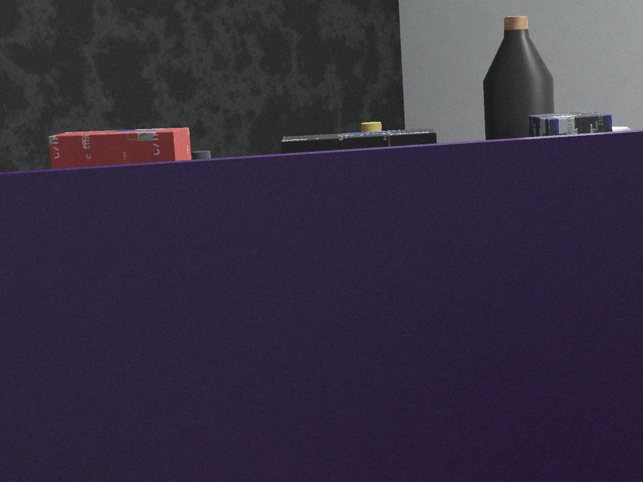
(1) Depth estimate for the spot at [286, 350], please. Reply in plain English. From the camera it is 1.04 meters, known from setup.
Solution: From what you told me, 1.04 meters.
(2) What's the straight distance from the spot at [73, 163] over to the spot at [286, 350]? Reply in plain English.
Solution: Straight line: 0.35 meters.
